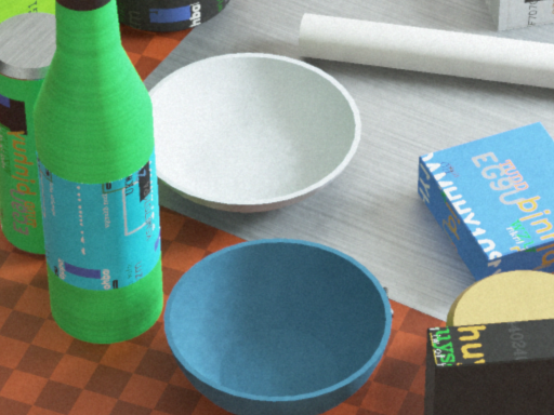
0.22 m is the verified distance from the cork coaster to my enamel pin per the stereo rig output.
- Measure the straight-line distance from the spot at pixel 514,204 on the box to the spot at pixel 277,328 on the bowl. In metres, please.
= 0.15
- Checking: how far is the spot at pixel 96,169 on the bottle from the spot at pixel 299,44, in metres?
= 0.27
